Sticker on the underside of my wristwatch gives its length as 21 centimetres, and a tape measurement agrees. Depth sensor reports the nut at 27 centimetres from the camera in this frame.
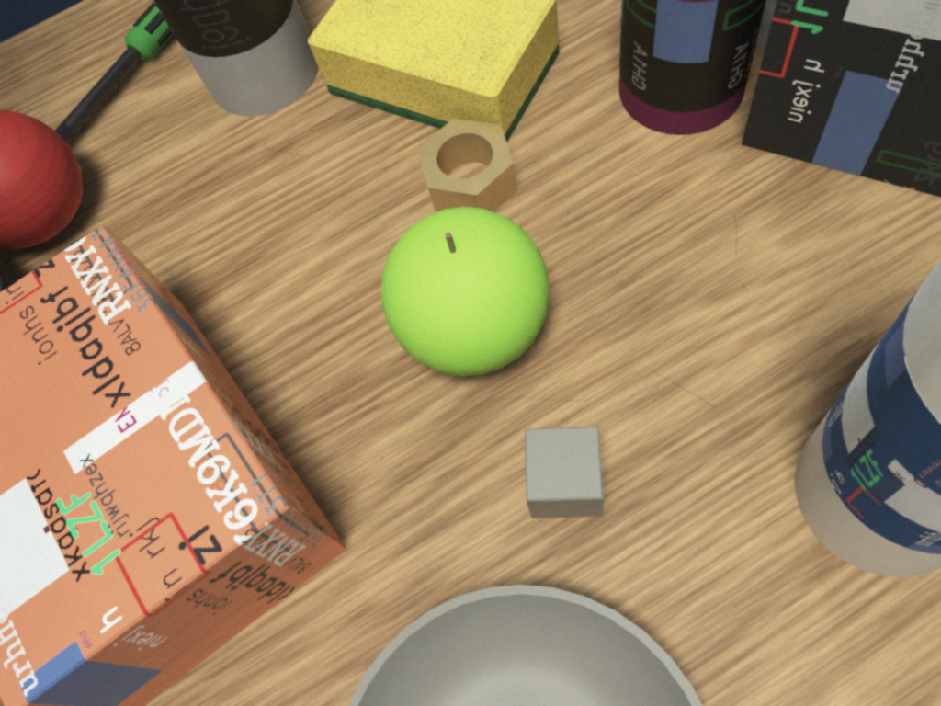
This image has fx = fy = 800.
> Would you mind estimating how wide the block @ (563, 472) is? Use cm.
2
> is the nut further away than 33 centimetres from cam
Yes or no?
no
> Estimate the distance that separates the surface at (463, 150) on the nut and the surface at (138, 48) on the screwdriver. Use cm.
14
